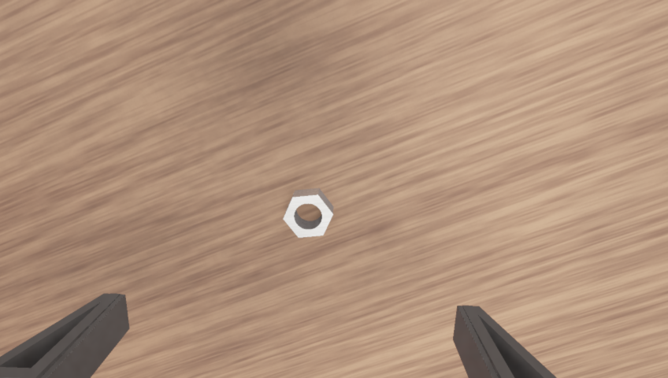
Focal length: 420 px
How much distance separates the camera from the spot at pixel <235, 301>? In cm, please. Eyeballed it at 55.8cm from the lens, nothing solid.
21.2cm.

